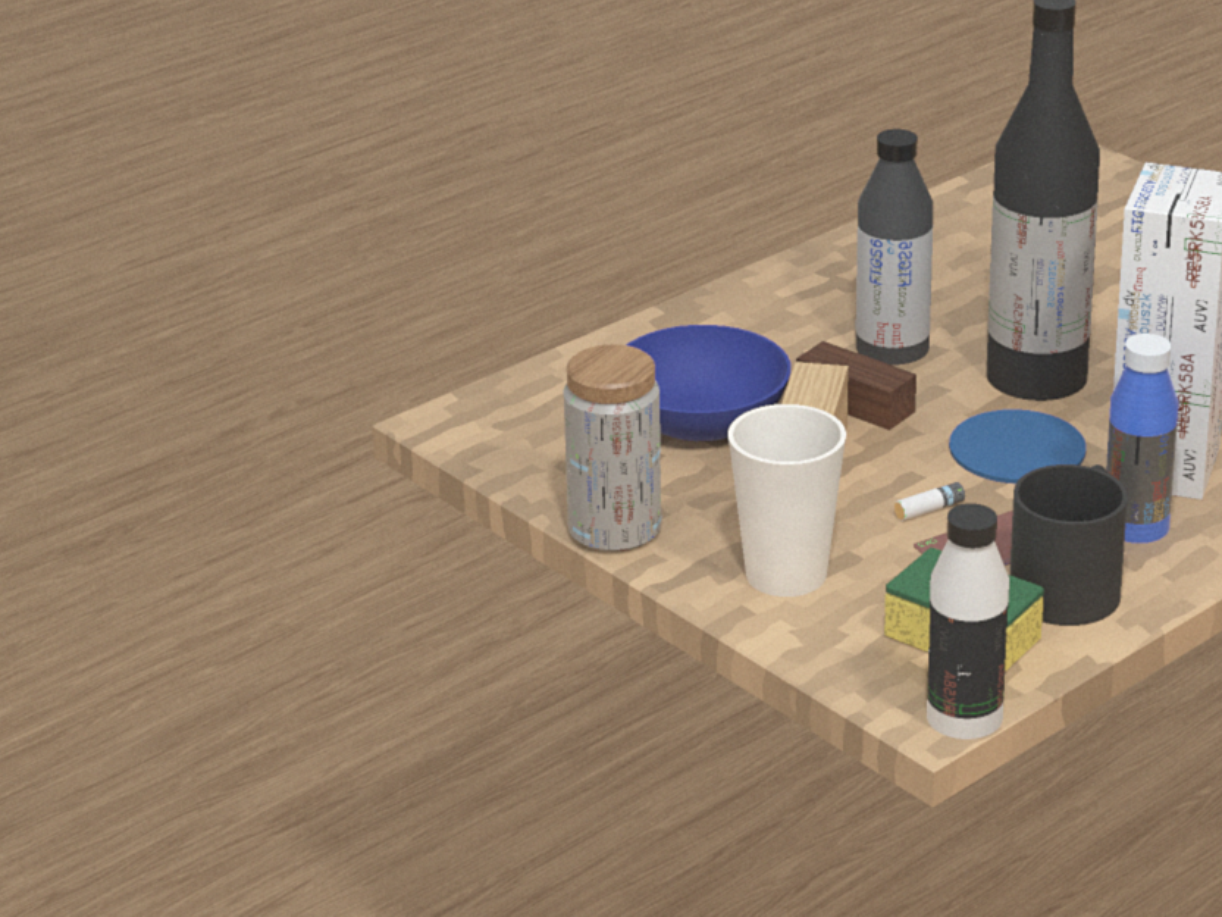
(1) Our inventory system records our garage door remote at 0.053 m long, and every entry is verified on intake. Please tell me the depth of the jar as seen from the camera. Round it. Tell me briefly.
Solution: About 2 m from the camera.
